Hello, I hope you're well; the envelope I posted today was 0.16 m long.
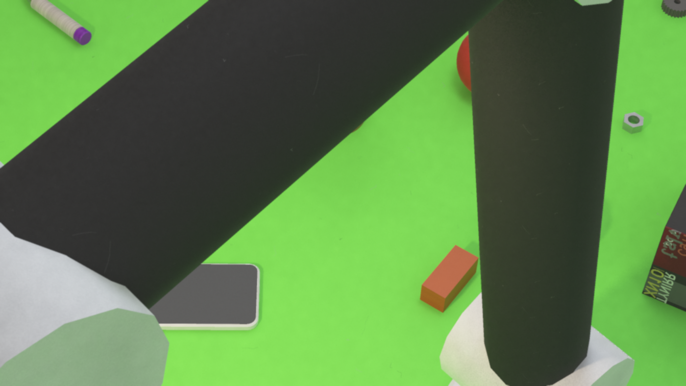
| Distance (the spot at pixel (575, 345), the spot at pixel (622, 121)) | 0.48 m |
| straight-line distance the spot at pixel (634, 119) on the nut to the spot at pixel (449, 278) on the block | 0.3 m |
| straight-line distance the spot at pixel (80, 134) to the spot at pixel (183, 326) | 0.69 m |
